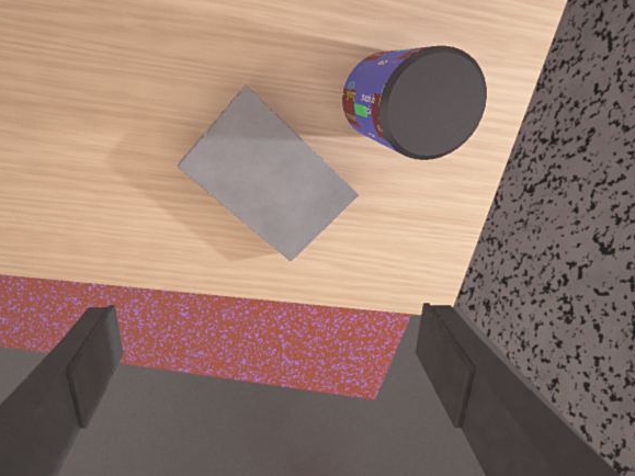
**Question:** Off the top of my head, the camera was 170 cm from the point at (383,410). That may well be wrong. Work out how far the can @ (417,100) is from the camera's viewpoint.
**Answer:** 28.9 cm.

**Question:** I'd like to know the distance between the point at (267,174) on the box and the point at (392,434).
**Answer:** 154.6 cm.

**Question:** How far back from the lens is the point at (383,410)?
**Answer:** 159 cm.

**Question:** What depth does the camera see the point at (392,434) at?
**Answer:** 164.6 cm.

